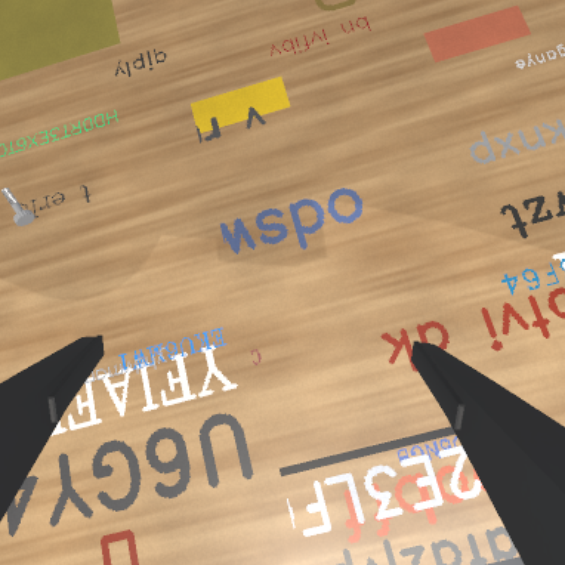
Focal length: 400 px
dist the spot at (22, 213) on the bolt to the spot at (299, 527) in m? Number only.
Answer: 0.151
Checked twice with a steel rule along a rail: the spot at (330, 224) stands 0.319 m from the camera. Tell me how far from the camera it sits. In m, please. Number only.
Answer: 0.319
